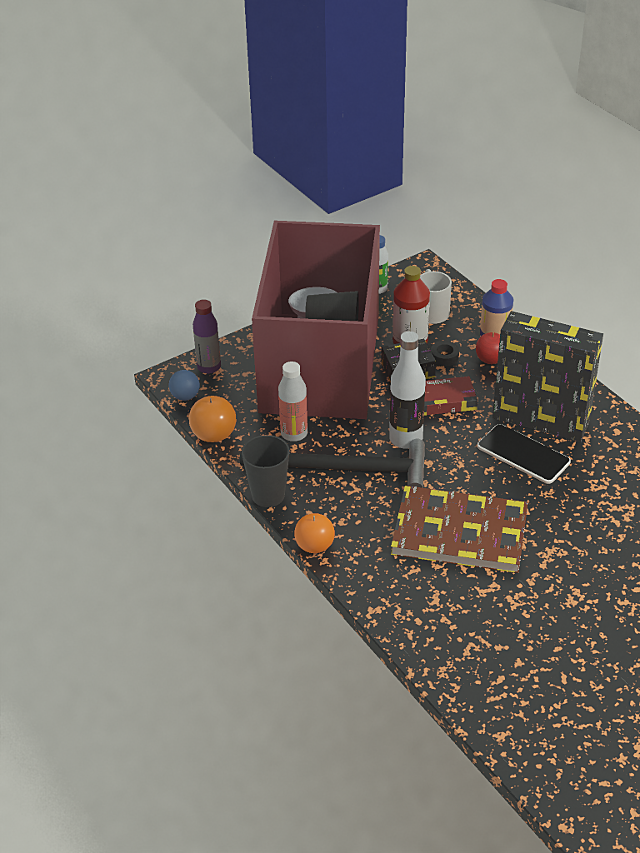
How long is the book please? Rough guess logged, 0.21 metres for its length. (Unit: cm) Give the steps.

Depth ~ 223.3 cm
Edge pixels: (397, 519), (522, 537)
Apparent size = sqrt((522 - 397)**2 + (537 - 519)**2) = 126 px
Focal length ~ 1350 px
Actual size = depth * apparent size / focal length = 223.3 * 126 / 1350 = 20.8 cm
